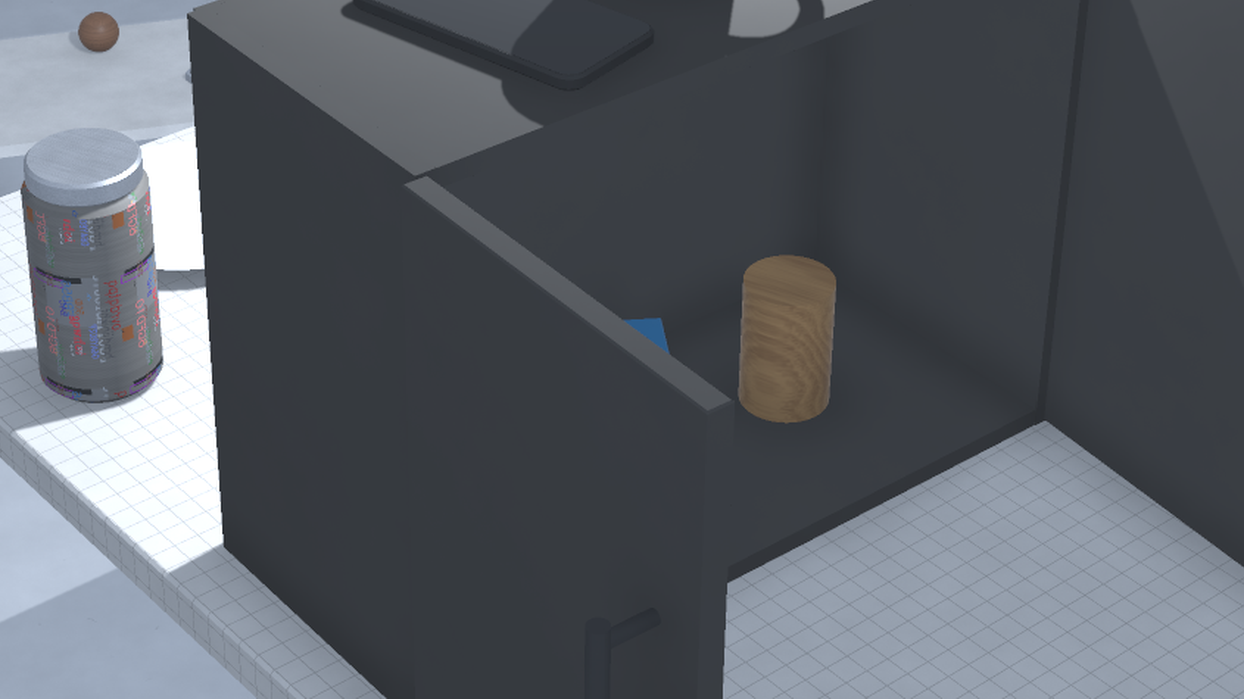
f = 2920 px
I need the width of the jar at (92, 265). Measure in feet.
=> 0.2
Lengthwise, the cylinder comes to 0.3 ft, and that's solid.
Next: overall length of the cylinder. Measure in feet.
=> 0.3
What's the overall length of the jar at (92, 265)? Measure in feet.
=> 0.5
